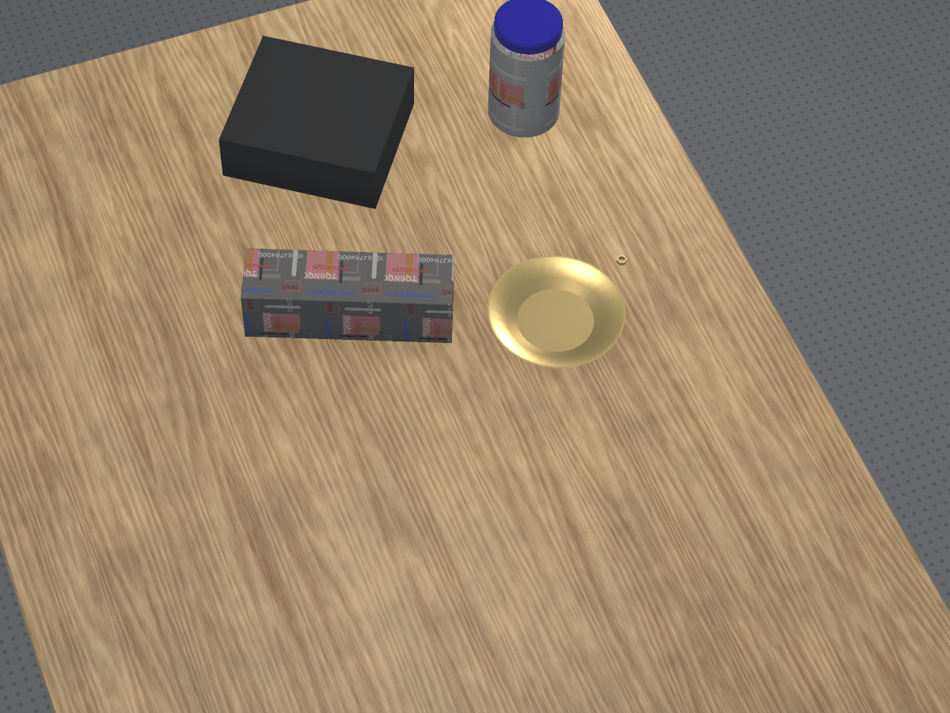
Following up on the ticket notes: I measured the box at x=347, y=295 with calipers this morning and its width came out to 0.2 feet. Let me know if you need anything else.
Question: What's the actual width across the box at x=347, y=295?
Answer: 0.2 feet

